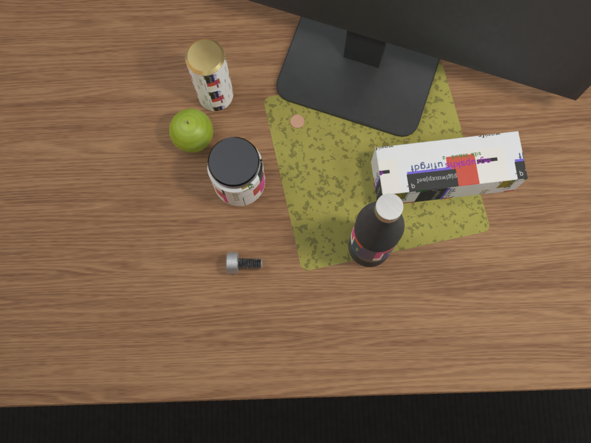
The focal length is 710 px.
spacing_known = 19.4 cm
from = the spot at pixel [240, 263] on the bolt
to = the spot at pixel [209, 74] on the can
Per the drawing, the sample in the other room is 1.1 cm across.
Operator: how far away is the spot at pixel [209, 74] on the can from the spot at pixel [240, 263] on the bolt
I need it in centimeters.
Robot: 19.4 cm
